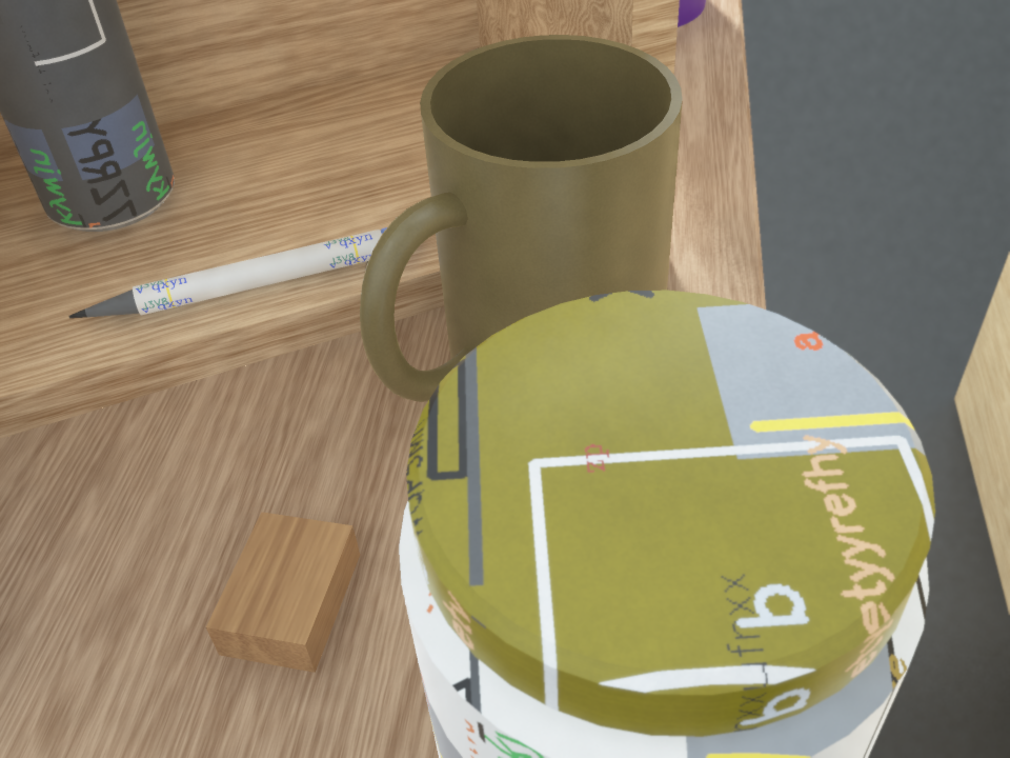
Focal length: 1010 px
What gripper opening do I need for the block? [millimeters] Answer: 32mm.
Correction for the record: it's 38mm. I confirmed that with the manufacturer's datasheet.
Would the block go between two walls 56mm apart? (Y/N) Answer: Y.
